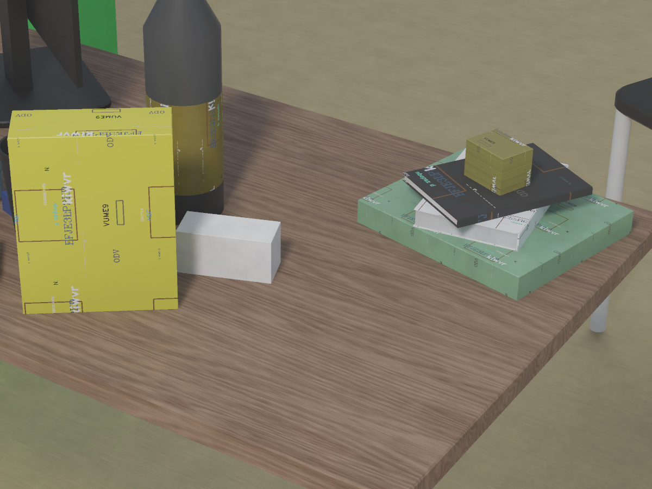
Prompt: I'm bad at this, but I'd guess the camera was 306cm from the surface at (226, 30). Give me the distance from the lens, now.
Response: Roughly 401cm

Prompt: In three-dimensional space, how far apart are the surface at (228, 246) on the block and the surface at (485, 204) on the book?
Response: Roughly 30cm

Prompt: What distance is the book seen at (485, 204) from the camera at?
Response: Roughly 183cm

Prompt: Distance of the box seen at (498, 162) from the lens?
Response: Roughly 183cm

